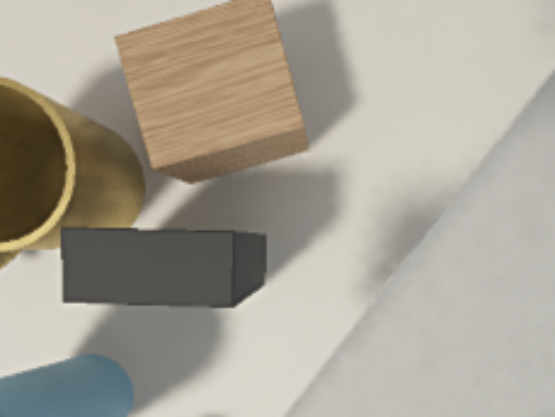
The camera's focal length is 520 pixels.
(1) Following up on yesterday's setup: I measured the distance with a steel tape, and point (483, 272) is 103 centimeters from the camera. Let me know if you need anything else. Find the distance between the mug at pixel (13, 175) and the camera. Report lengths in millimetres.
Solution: about 283mm
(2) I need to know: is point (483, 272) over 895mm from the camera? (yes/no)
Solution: yes
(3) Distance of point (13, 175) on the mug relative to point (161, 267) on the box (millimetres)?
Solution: about 140mm
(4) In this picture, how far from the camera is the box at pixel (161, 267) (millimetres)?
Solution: about 187mm
